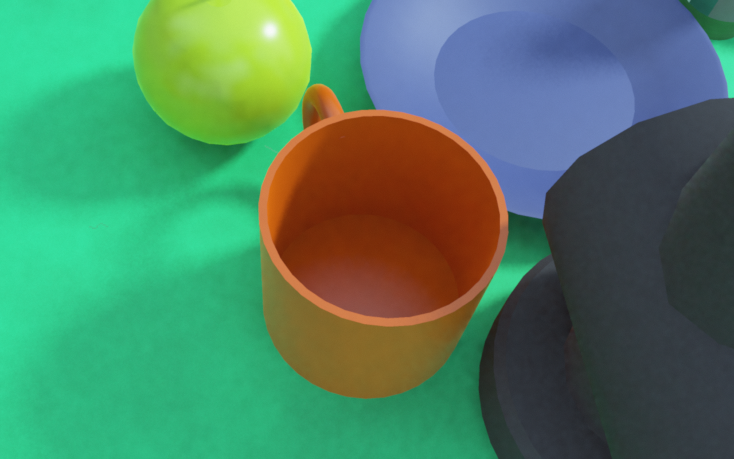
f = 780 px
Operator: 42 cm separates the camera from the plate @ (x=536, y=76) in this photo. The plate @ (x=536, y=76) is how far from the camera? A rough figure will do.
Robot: 42 cm
